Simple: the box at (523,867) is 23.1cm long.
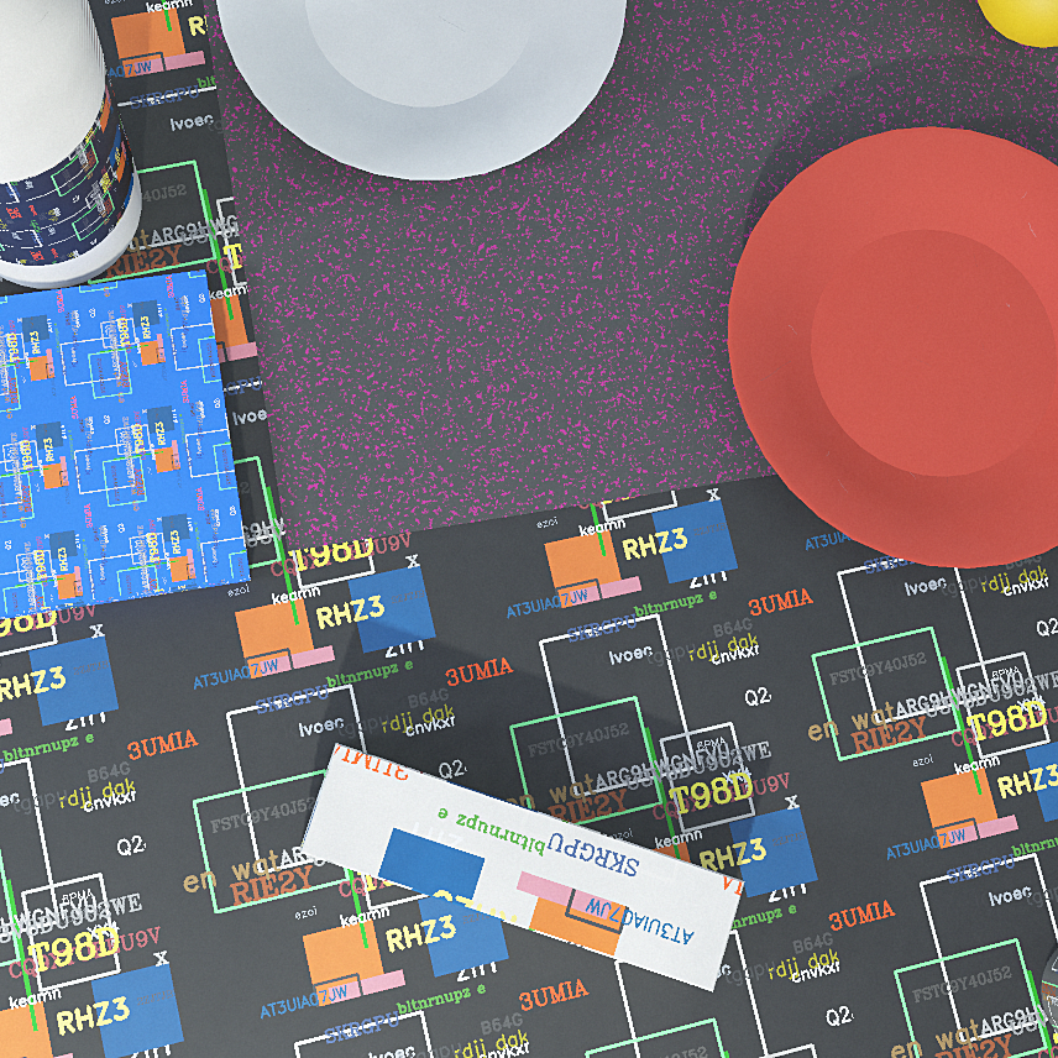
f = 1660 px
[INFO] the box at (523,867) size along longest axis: 23.1cm
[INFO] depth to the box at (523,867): 88.3cm
